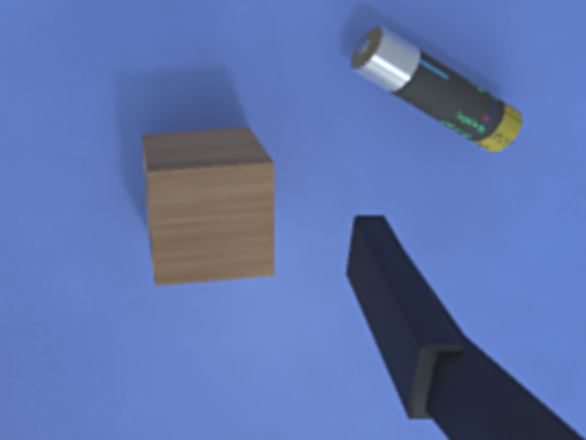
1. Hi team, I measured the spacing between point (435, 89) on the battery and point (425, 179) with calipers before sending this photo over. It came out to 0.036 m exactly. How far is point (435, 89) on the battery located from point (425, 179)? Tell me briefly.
I get 0.036 m.
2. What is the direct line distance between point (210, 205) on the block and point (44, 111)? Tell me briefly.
0.057 m
